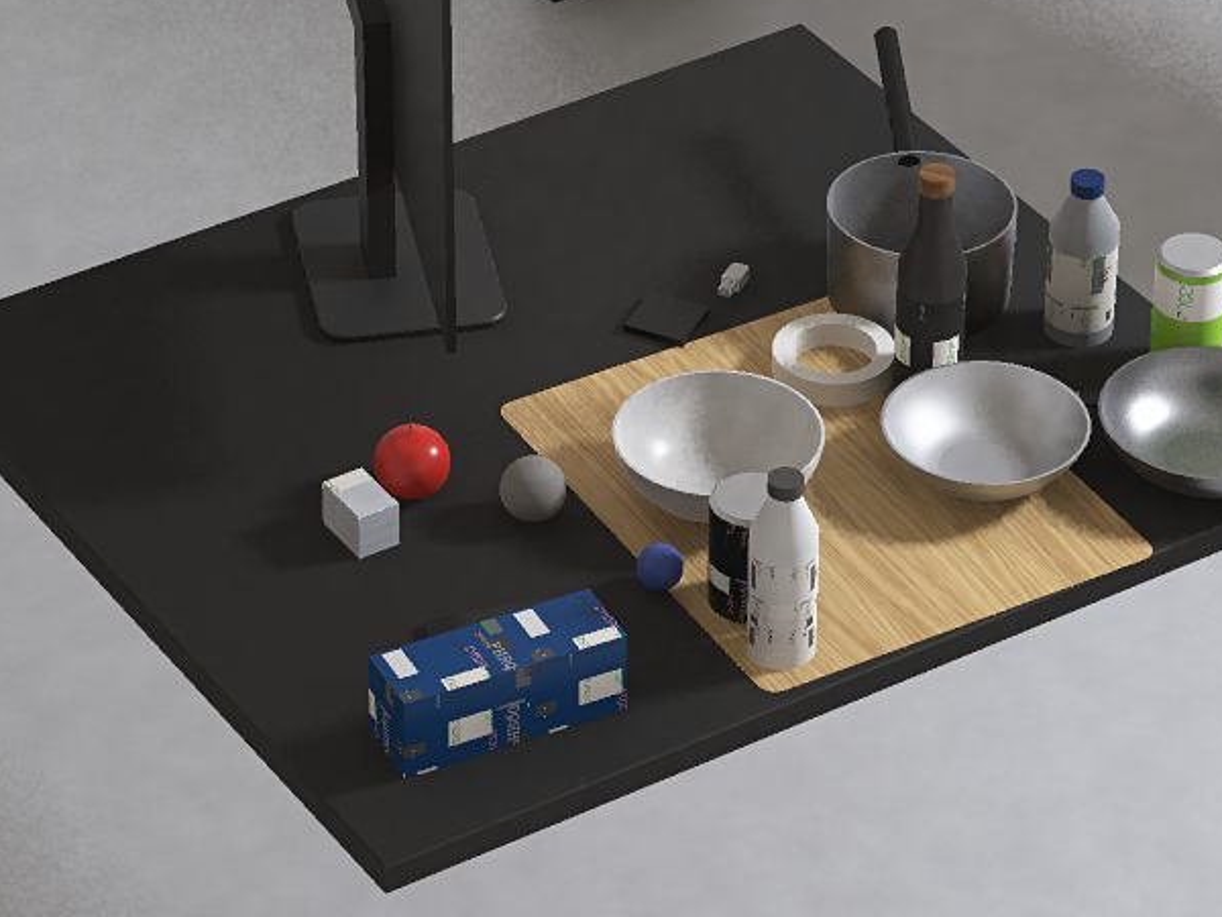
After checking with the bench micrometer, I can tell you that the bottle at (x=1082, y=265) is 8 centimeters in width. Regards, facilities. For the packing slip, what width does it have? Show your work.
Physical size ≈ 8.0 cm, as given
No estimate is needed, so the answer is 8.0 cm.
